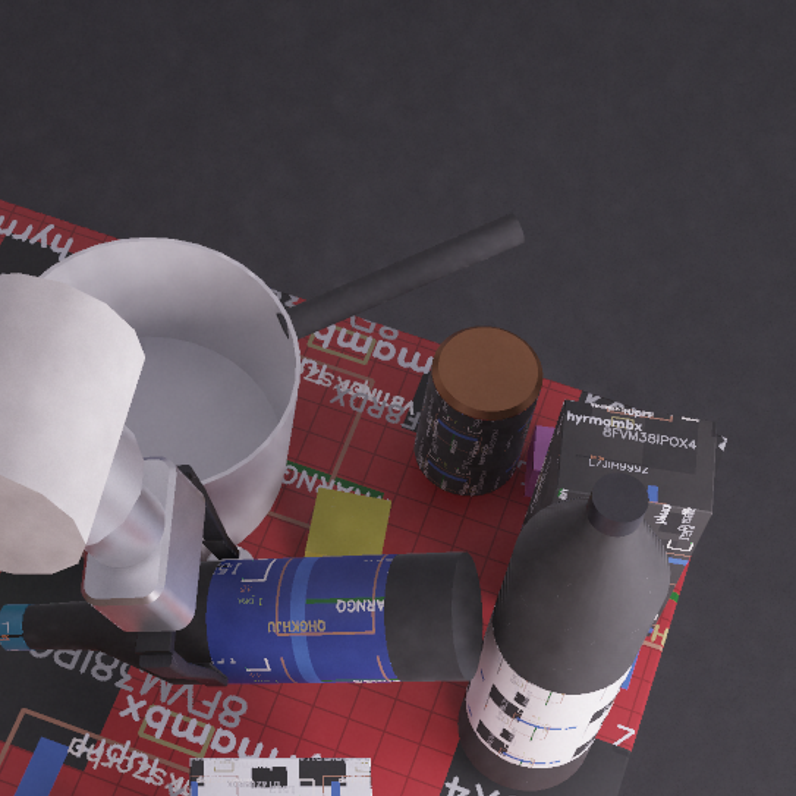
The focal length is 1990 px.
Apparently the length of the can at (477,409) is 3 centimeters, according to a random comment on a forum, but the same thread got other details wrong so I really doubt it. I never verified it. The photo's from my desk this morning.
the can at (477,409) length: 12 centimeters.
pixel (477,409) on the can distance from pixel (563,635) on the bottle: 25 centimeters.
